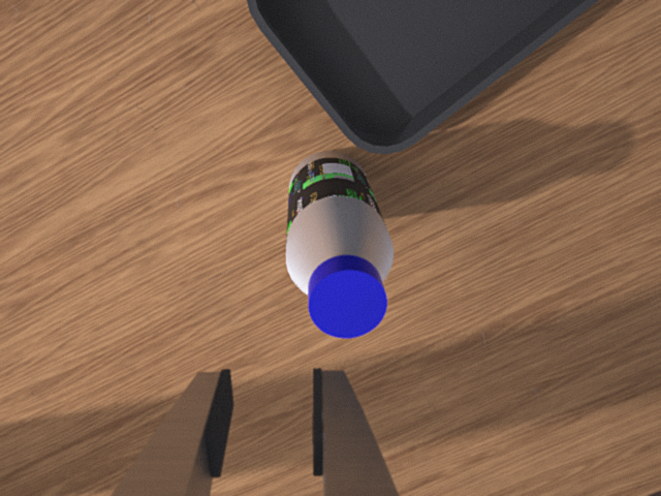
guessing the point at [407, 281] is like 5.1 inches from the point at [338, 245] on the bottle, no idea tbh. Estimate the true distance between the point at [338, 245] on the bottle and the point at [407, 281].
About 6 inches, straight-line.

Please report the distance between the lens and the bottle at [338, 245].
The camera is 8.2 inches from the bottle at [338, 245].

